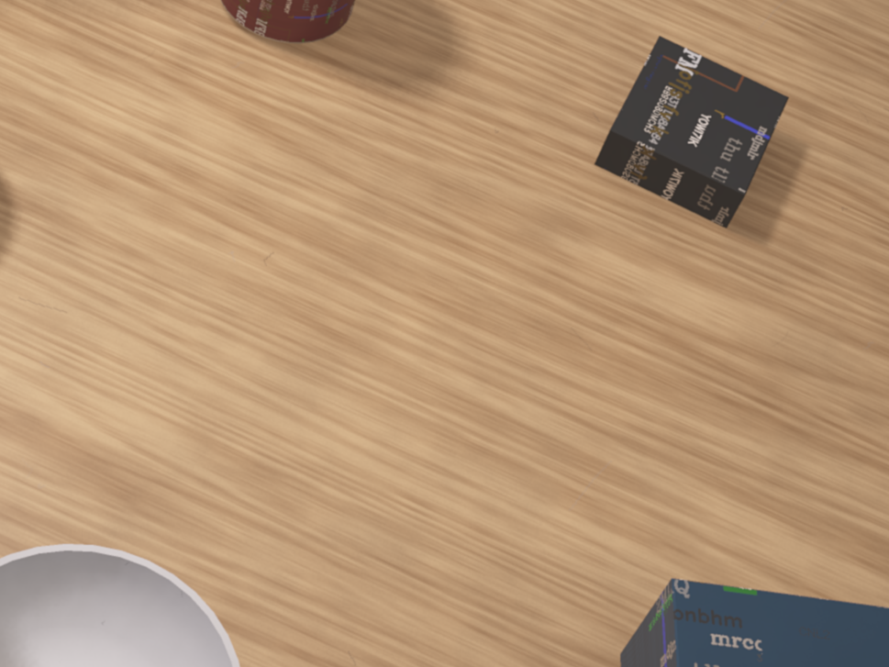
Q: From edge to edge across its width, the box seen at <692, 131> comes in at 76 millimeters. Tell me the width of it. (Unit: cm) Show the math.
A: True size = 7.6 cm, as given
No estimate is needed, so the answer is 7.6 cm.
